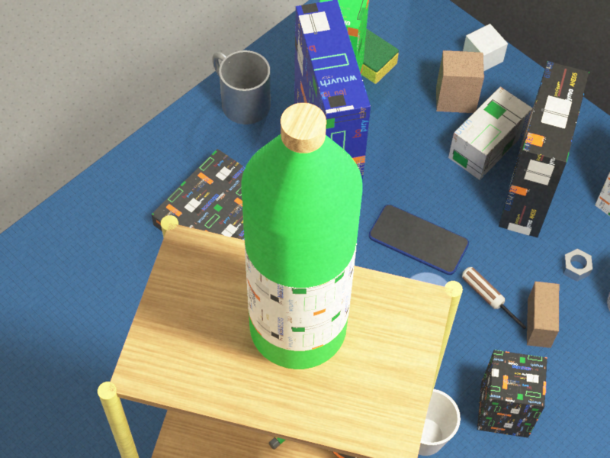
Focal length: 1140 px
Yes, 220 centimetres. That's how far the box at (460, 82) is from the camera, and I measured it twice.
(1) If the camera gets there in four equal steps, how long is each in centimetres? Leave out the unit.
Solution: 55
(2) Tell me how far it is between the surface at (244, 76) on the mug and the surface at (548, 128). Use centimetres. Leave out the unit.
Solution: 64.5
